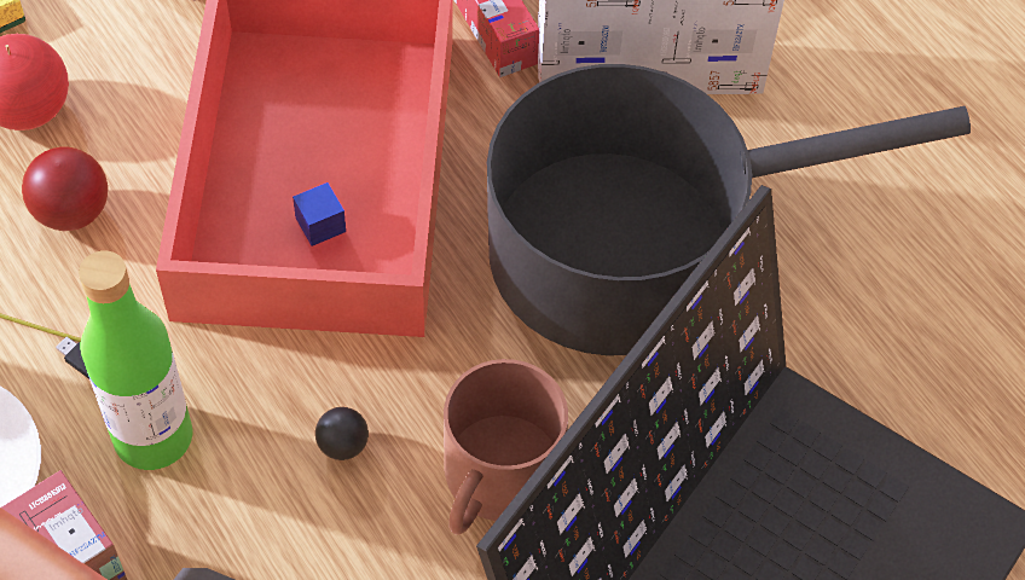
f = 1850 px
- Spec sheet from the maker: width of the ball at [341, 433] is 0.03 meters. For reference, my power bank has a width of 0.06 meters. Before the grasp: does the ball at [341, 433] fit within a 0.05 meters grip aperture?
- Yes.
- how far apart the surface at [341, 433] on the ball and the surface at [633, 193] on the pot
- Straight line: 0.26 meters.
